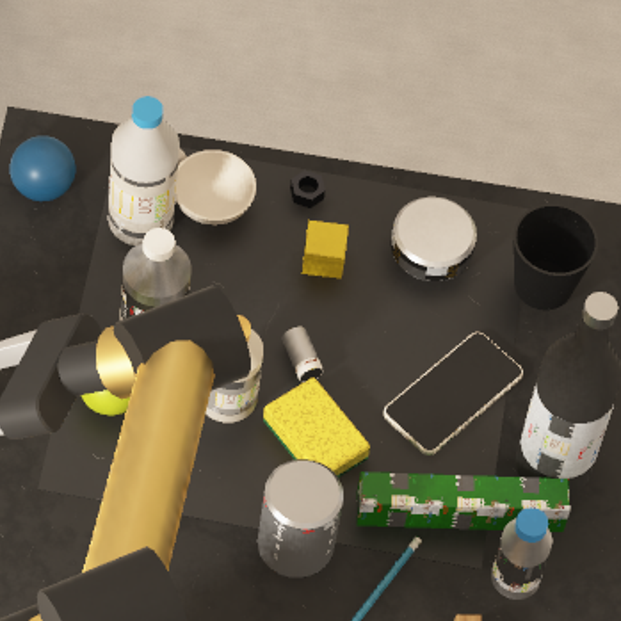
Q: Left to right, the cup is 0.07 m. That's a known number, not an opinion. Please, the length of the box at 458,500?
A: 0.17 m
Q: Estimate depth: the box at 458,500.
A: 2.59 m
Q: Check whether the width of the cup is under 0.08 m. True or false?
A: true
